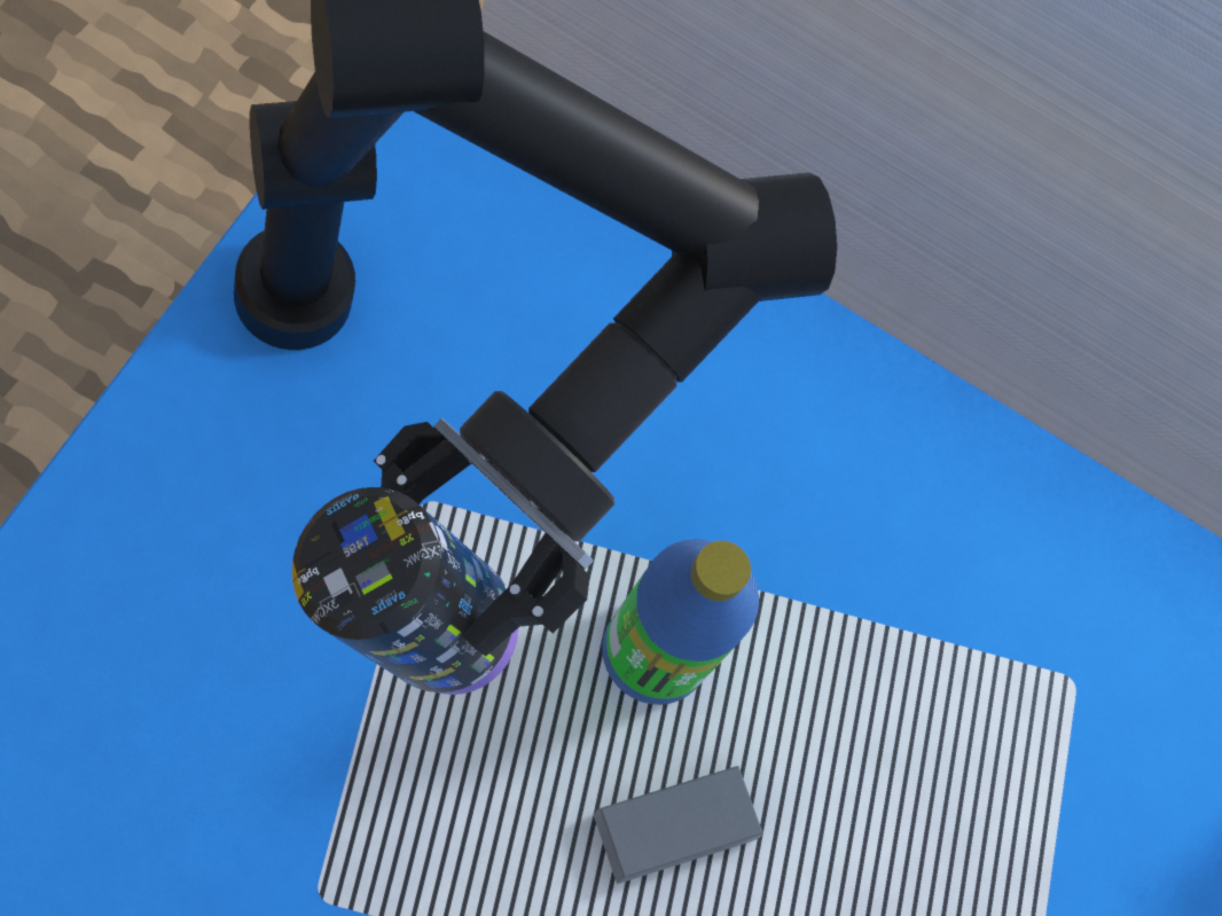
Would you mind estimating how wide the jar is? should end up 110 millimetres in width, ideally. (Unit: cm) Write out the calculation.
Depth ≈ 93.0 cm
Endpoints: (362, 653), (452, 533)
Apparent size = sqrt((452 - 362)^2 + (653 - 533)^2) = 150 px
Focal length ≈ 2140 px
Actual size = depth * apparent size / focal length = 93.0 * 150 / 2140 = 6.5 cm
